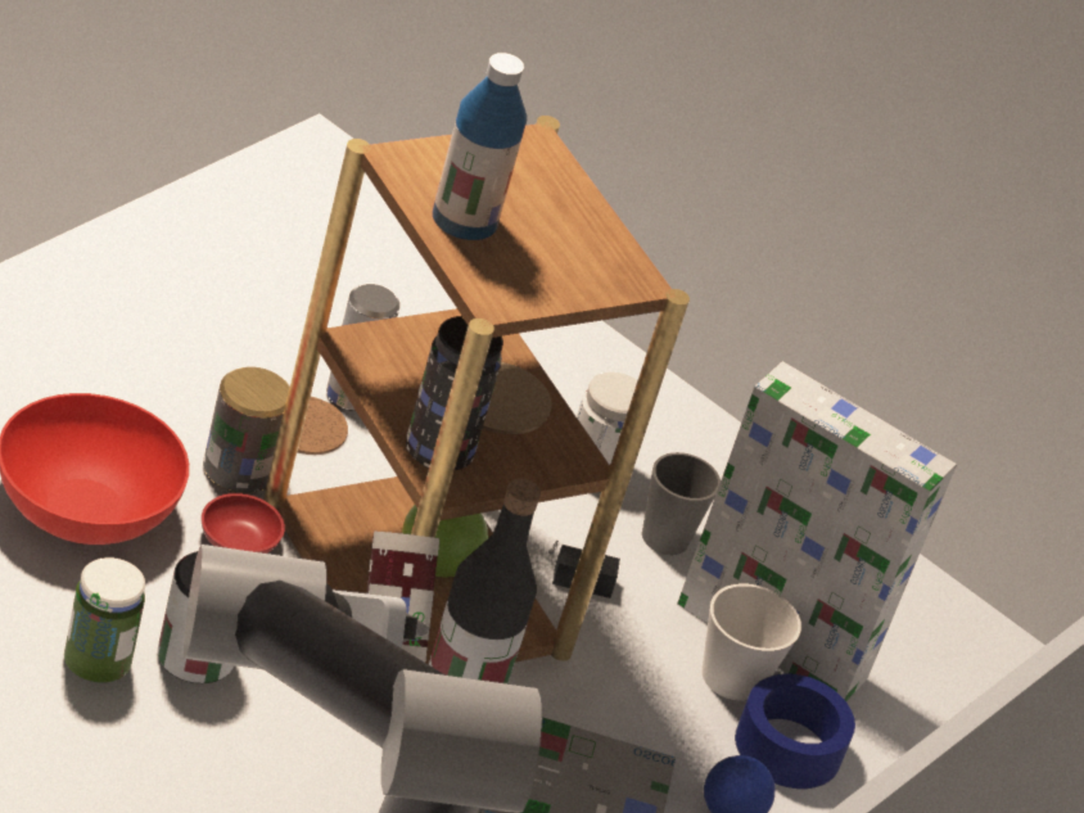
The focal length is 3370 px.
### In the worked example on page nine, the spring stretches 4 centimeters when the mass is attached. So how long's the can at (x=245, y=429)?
12 centimeters.

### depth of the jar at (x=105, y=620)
307 centimeters.

